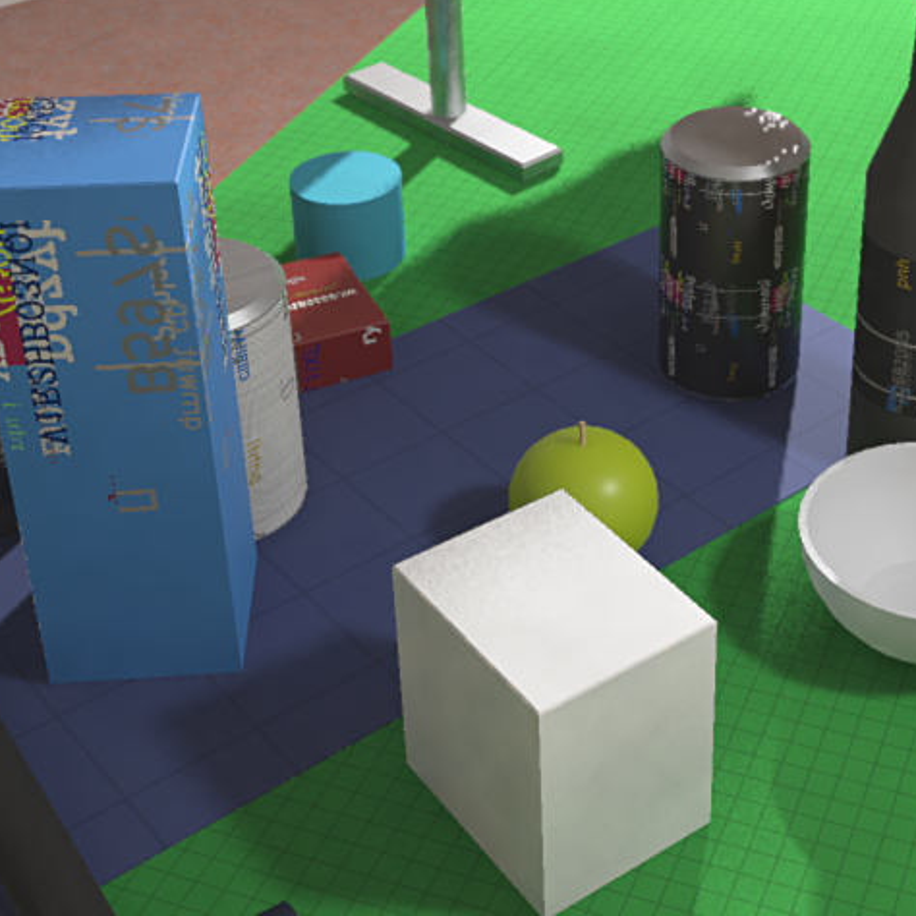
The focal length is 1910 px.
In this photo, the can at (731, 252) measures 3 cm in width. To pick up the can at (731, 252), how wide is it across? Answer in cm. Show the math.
Physical size ≈ 3.0 cm, as given
So the width is 3.0 cm.
